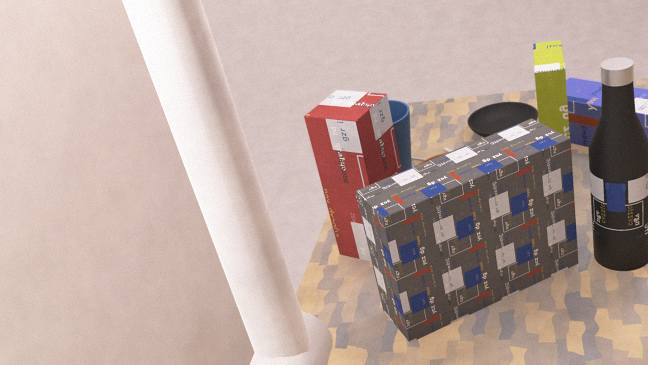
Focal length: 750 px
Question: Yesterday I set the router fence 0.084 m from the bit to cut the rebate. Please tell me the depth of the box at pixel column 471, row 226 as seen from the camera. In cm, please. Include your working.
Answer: Physical span ≈ 22.7 cm
Endpoints: (374, 270), (573, 188)
Span in pixels = √((573 - 374)² + (270 - 188)²) = 215 px
Depth = focal length · physical span / span in pixels = 750 · 22.7 / 215 = 79.2 cm
